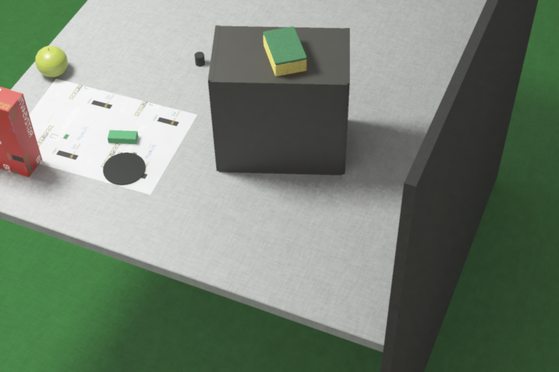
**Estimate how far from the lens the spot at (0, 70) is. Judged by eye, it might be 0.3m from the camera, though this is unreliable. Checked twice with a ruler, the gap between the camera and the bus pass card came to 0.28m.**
3.66m

